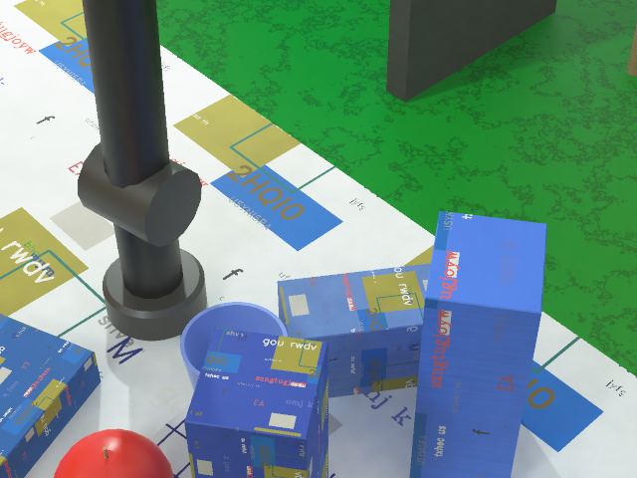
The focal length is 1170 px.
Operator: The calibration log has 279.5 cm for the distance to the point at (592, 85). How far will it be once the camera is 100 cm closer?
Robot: 179.5 cm
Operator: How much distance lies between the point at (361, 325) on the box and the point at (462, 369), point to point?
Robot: 15.3 cm
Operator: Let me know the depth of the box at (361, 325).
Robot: 106.3 cm
